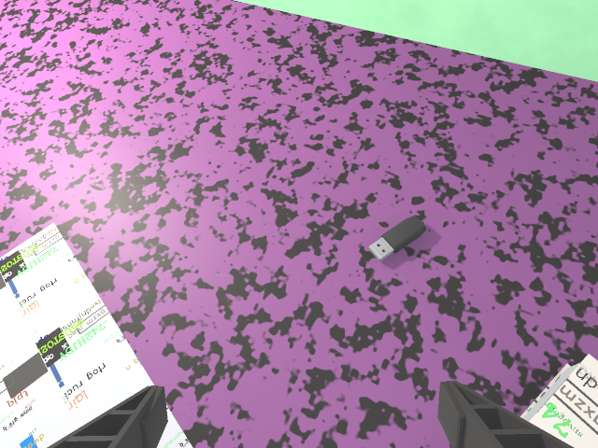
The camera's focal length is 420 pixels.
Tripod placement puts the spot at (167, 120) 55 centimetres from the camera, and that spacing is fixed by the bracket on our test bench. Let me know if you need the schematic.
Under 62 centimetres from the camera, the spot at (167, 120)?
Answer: Yes.
